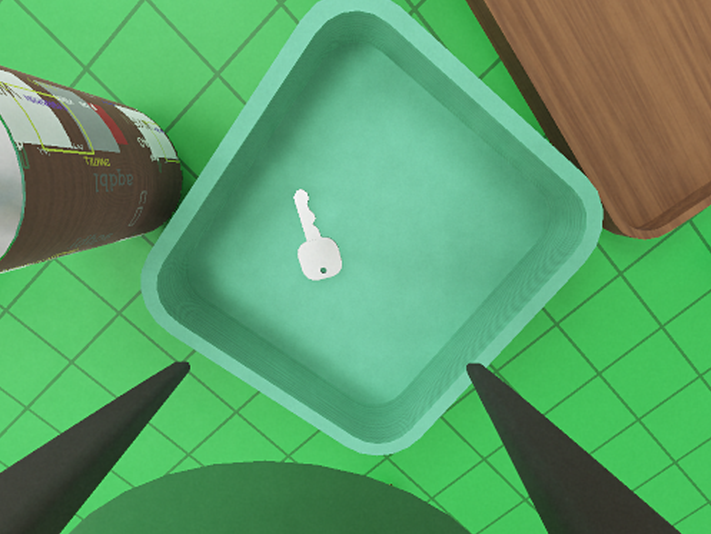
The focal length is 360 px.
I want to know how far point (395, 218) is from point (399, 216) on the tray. about 0.003 m
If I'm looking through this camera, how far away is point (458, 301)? about 0.225 m
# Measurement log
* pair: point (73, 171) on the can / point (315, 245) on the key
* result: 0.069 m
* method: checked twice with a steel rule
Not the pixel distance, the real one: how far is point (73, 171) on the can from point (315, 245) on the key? 0.069 m
